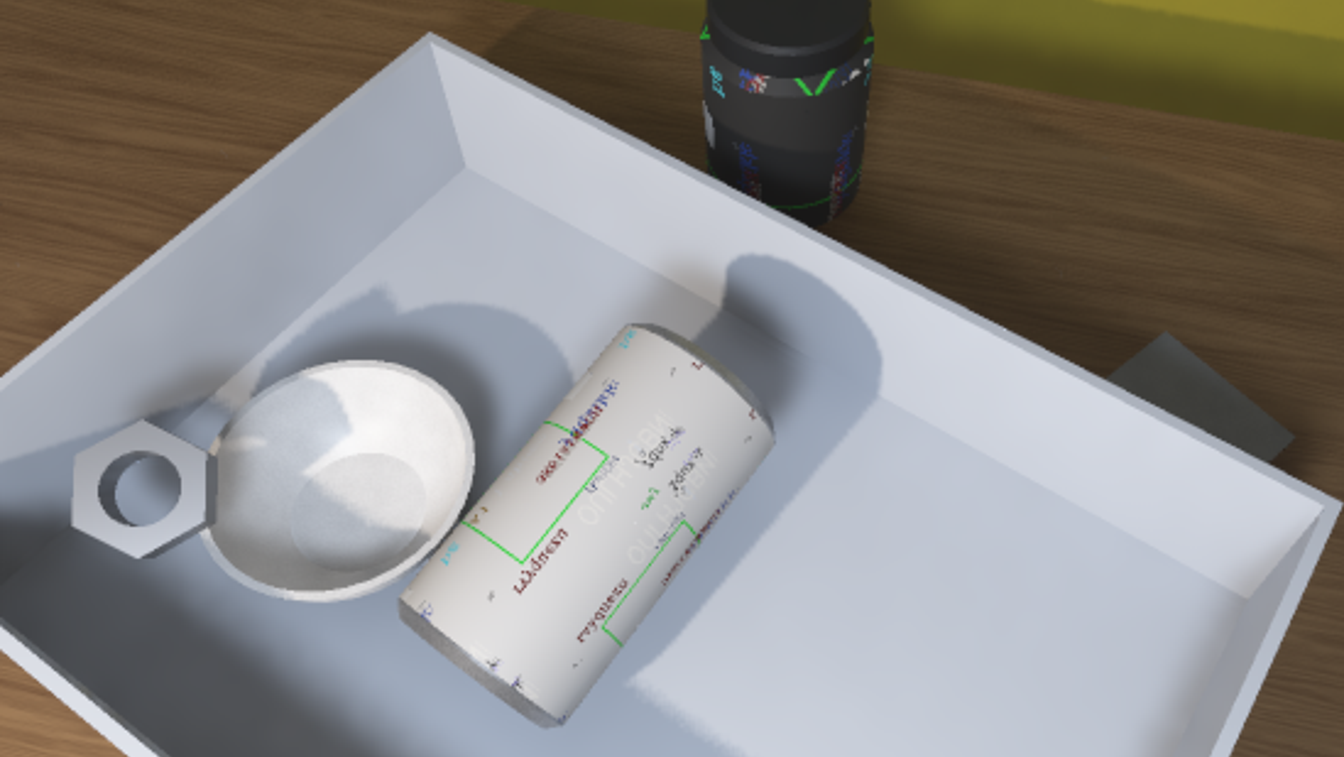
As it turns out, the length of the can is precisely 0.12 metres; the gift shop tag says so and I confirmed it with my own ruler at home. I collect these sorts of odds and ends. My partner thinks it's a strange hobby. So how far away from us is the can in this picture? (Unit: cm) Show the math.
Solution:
Actual size = 12.0 cm (your figure)
Opposite edges: (471, 674), (711, 355)
Size in pixels = sqrt((711 - 471)^2 + (674 - 355)^2) = 399 px
Focal length: about 1220 px
Distance = focal length * actual size / size in pixels = 1220 * 12.0 / 399 = 36.7 cm
